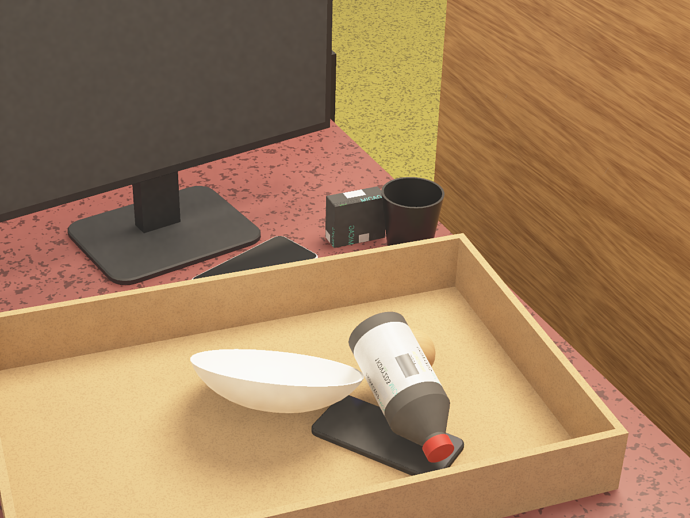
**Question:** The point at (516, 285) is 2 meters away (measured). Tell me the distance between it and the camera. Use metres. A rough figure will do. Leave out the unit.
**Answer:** 2

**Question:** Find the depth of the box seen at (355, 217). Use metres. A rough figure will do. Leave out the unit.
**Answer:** 1.7

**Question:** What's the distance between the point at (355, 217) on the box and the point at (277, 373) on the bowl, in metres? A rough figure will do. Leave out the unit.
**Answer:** 0.3

